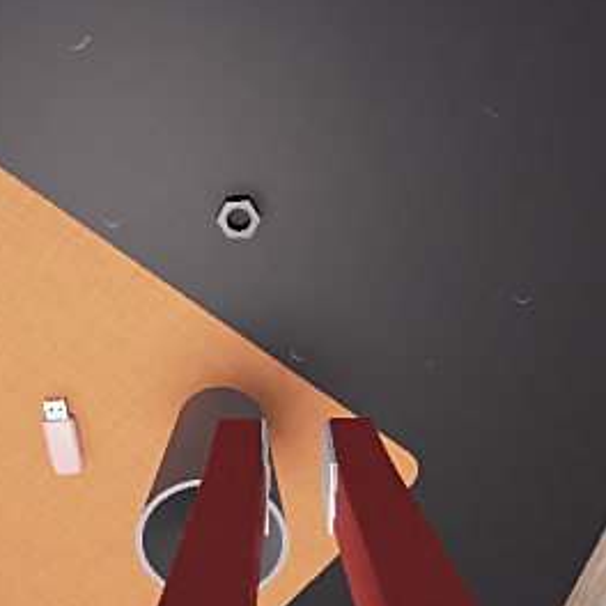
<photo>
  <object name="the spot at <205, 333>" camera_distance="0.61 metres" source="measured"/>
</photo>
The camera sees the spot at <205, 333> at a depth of 0.61 metres.
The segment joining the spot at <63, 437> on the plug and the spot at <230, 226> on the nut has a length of 0.21 metres.
